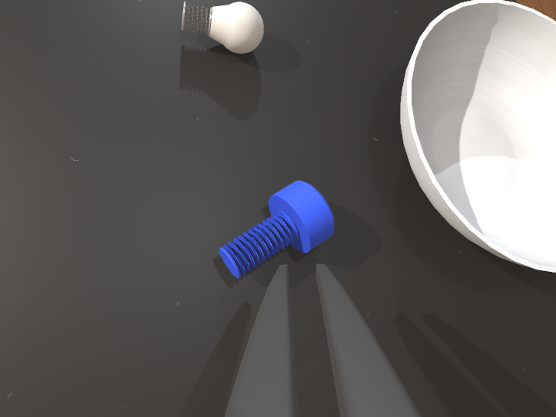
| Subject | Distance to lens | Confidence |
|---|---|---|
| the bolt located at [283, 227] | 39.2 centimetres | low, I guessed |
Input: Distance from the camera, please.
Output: 21.1 centimetres.
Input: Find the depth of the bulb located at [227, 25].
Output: 23.4 centimetres.
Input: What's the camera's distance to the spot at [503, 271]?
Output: 27.6 centimetres.
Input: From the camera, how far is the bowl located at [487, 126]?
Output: 30 centimetres.
